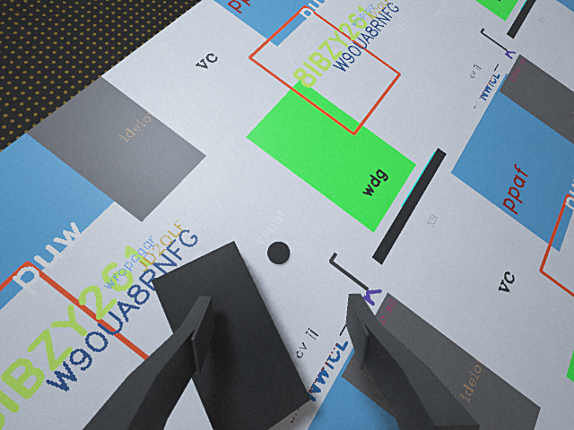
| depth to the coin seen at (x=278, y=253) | 19.7 cm |
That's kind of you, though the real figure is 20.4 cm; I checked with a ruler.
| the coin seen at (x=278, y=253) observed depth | 20.4 cm |
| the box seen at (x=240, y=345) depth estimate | 14.6 cm |
